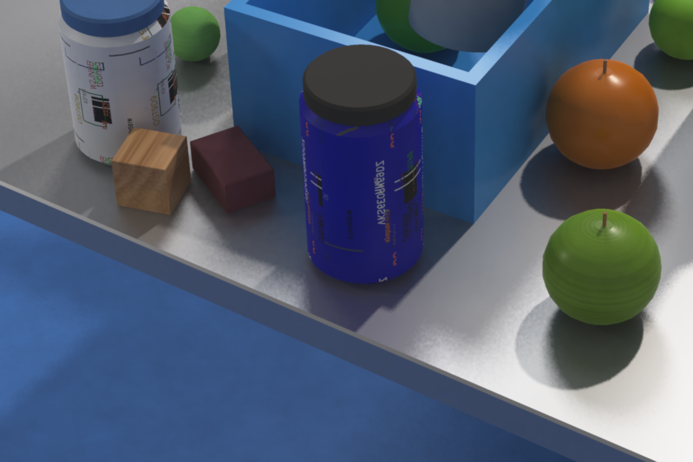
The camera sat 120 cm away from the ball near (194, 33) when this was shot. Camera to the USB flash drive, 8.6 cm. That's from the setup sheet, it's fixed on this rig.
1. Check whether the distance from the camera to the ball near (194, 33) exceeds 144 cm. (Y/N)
N
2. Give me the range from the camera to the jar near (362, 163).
approximately 101 cm
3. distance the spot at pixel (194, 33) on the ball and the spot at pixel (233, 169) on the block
approximately 13 cm
